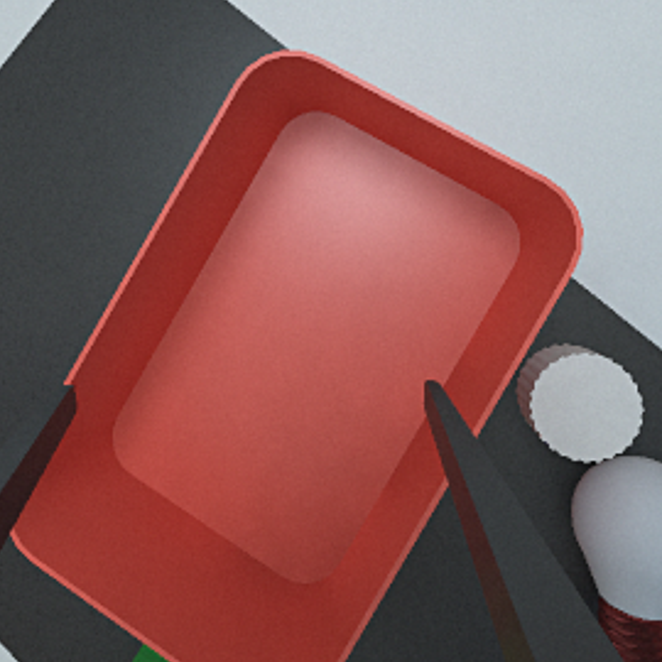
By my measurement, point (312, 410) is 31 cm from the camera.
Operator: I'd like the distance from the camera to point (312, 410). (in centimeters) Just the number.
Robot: 31
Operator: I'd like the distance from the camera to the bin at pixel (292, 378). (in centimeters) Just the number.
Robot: 30.9
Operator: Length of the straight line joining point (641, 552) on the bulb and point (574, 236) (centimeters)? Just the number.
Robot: 13
